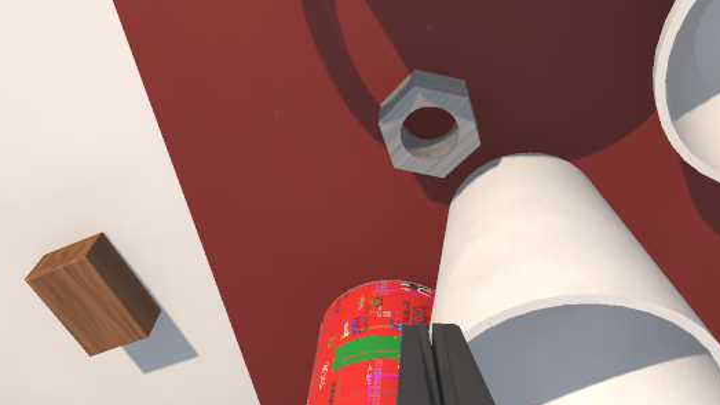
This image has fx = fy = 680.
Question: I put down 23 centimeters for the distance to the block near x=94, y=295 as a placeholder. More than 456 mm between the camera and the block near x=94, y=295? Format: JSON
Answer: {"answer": false}

